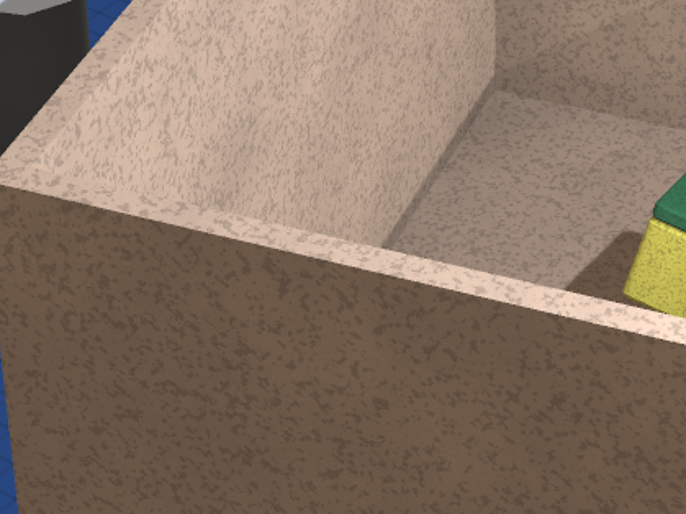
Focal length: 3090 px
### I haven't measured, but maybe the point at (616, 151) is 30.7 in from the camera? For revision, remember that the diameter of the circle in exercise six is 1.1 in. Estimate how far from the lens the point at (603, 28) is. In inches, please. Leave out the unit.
48.2

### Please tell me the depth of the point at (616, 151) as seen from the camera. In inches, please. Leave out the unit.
48.3

